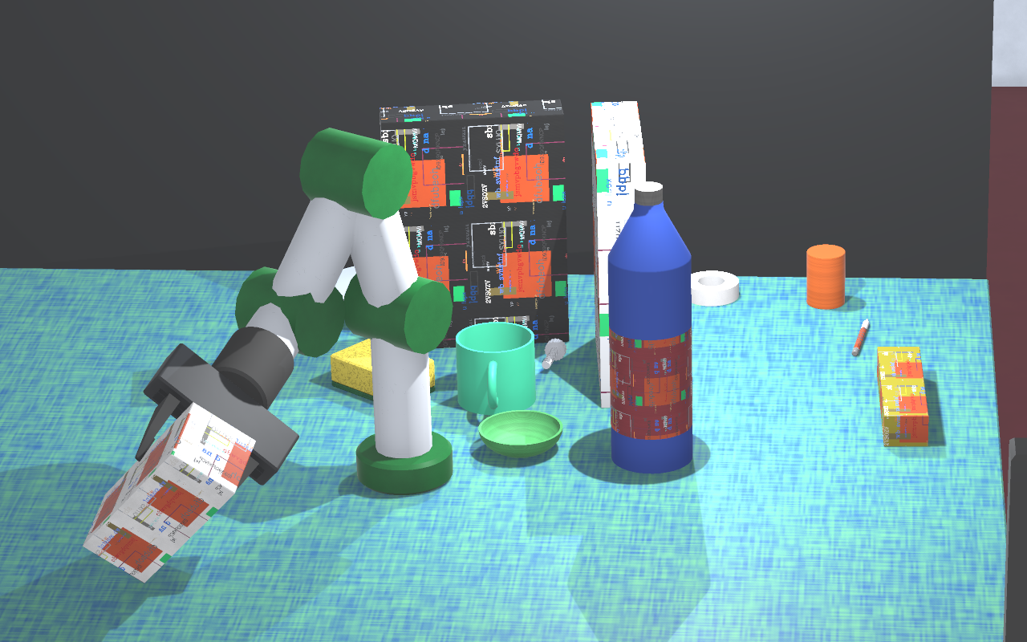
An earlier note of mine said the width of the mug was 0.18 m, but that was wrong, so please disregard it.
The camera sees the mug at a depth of 3.79 m.
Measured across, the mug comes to 0.09 m.
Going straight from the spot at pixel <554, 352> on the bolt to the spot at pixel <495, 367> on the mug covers 0.17 m.
